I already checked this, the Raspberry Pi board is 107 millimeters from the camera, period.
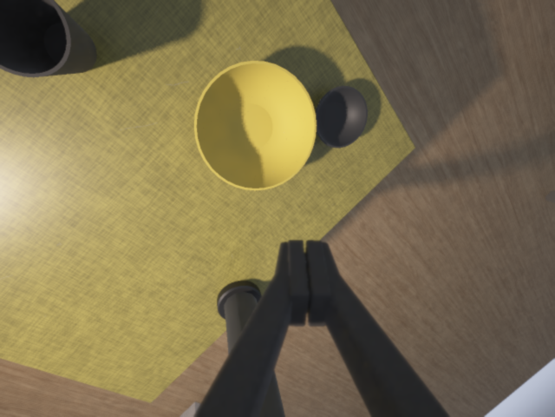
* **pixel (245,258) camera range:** 496 millimeters.
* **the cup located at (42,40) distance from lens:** 301 millimeters.
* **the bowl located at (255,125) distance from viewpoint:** 404 millimeters.
